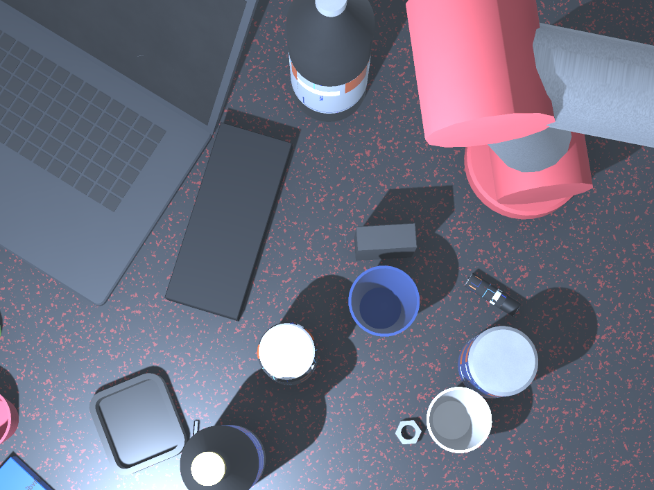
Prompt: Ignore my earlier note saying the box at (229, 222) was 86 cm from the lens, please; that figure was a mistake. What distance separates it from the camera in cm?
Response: approximately 141.5 cm

